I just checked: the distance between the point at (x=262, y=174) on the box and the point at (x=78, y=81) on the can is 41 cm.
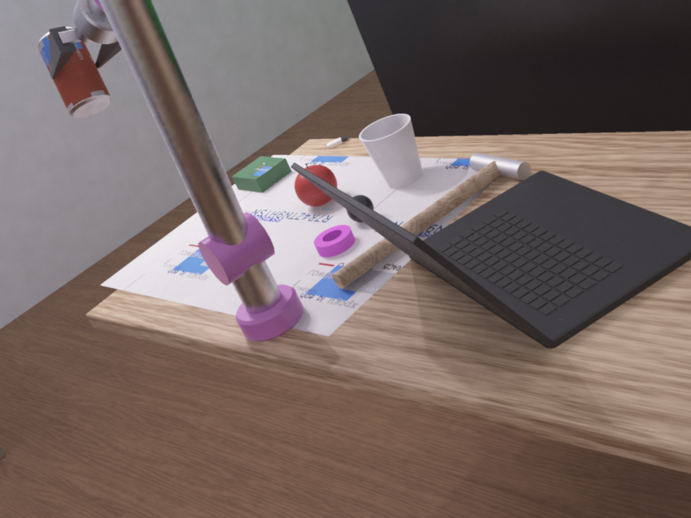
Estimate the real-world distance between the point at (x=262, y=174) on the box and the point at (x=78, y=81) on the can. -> 41 cm.
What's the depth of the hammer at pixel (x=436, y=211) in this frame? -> Approx. 132 cm.
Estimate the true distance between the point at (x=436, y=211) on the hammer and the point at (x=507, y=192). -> Approx. 10 cm.
